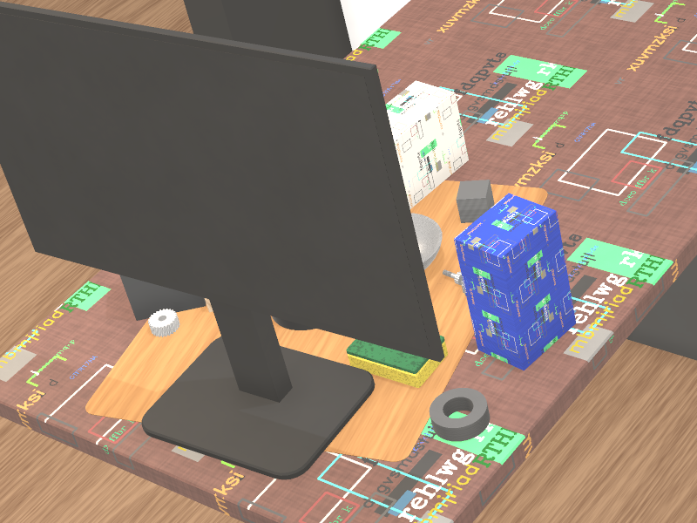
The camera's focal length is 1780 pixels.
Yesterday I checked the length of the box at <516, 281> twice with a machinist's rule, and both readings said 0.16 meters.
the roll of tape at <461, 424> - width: 0.05 meters
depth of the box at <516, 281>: 1.66 meters
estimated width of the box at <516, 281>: 0.1 meters
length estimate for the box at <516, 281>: 0.16 meters
